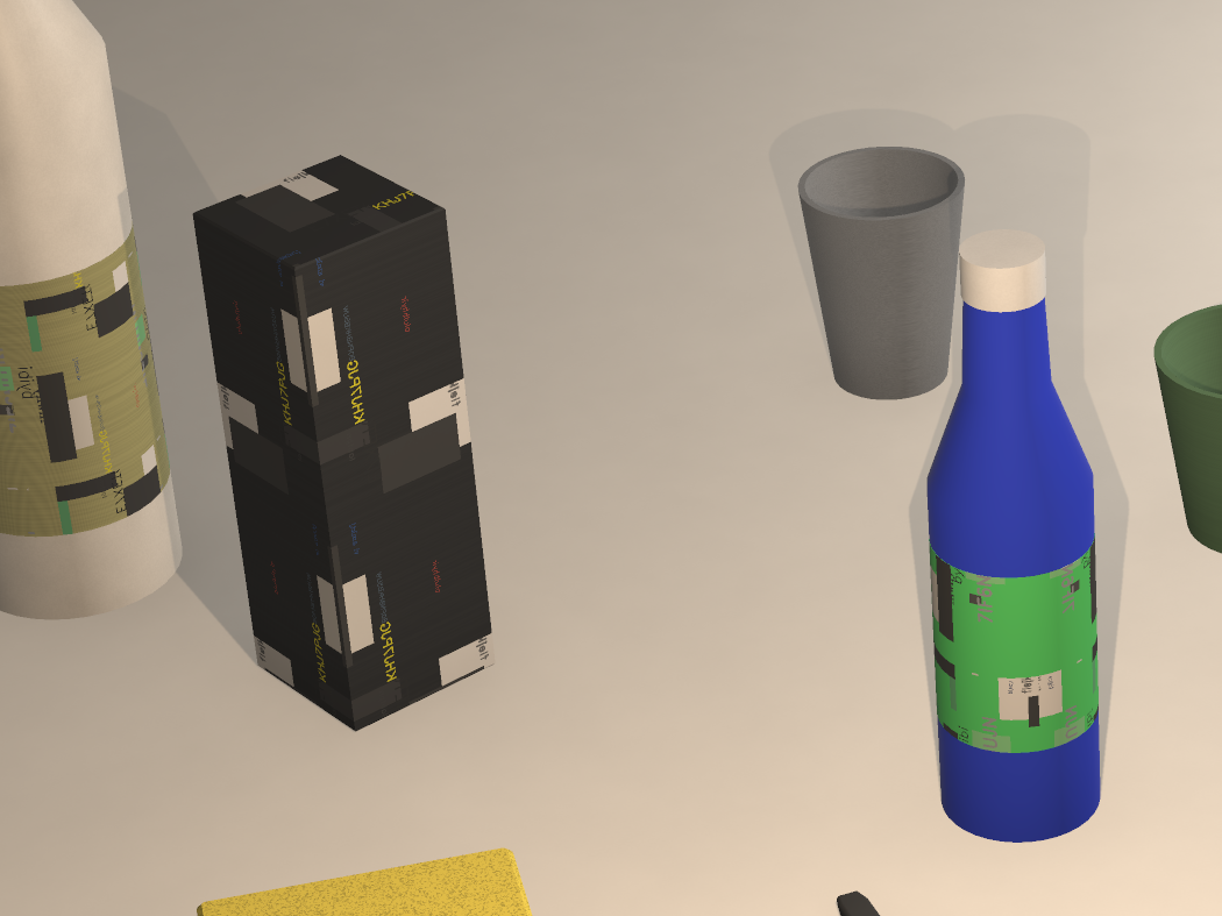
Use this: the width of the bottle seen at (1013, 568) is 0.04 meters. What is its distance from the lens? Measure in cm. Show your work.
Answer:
True size = 4.0 cm (as stated)
Edges: (929, 538), (1094, 533)
Size in pixels = √((1094 − 929)² + (538 − 533)²) = 165 px
Focal length ≈ 4070 px
Distance = focal length × true size ÷ size in pixels = 4070 × 4.0 ÷ 165 = 98.7 cm
